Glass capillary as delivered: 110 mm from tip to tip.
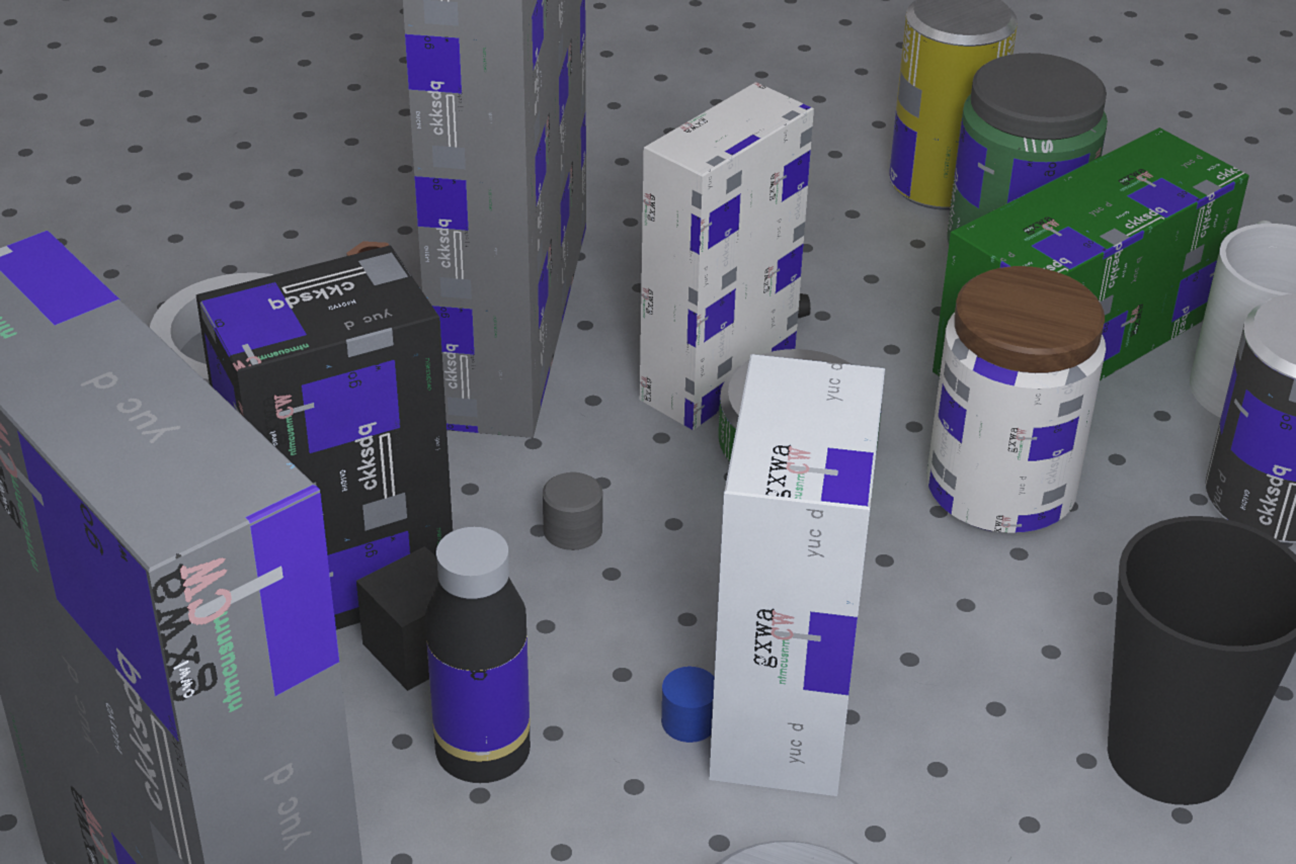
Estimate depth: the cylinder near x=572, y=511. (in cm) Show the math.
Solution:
Real size ≈ 2.9 cm
Endpoints: (543, 511), (601, 511)
Size in pixels = 601 - 543 = 58 px
Focal length ≈ 2070 px
Depth = focal length · real size / size in pixels = 2070 · 2.9 / 58 = 103.5 cm
